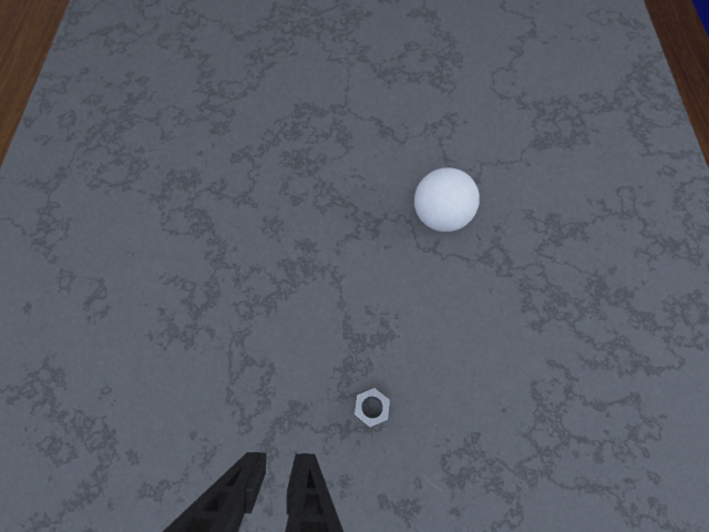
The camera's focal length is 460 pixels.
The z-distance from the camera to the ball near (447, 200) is 386 mm.
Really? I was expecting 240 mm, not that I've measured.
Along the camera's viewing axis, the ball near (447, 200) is 386 mm out.
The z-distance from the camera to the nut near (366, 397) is 357 mm.
